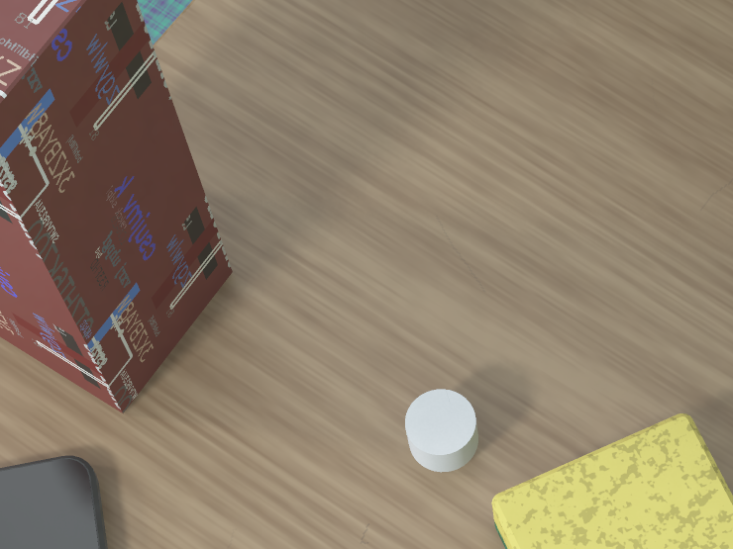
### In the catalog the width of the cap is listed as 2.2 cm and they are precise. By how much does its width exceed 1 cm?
1.2 cm

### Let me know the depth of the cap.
72.7 cm

